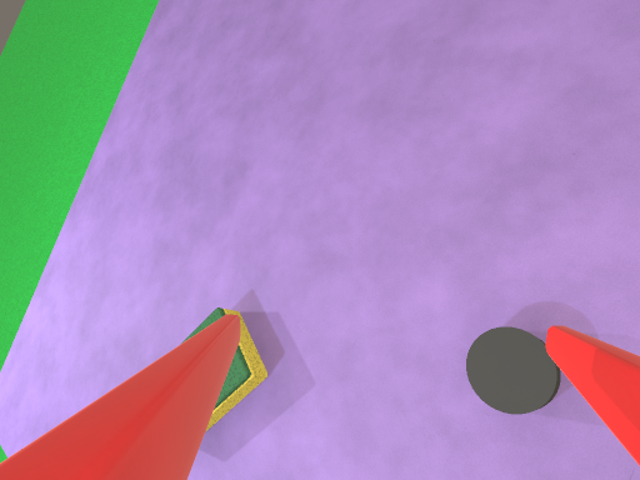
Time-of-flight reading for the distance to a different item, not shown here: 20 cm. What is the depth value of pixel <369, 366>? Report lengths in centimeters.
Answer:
29.1
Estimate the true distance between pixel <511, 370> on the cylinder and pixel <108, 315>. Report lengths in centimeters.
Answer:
43.8
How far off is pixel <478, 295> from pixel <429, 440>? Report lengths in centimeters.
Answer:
9.5
